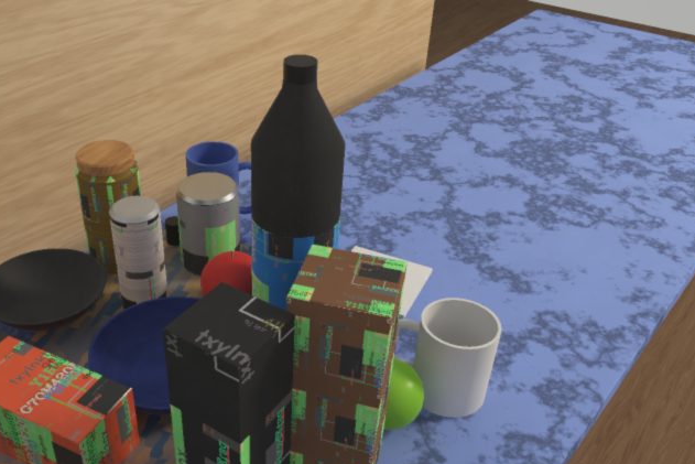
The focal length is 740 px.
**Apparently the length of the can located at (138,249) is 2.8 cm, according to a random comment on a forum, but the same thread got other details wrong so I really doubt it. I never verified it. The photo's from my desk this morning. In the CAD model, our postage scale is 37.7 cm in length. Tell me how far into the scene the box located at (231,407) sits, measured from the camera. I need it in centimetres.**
approximately 51.1 cm

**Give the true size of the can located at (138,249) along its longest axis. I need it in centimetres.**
approximately 11.7 cm

